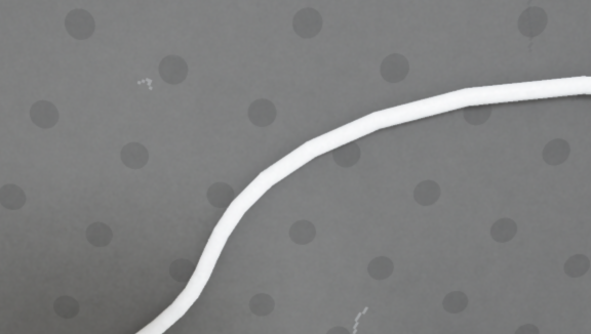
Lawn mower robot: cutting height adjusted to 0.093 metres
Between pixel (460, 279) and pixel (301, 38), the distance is 0.062 metres.
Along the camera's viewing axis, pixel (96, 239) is 0.126 metres out.
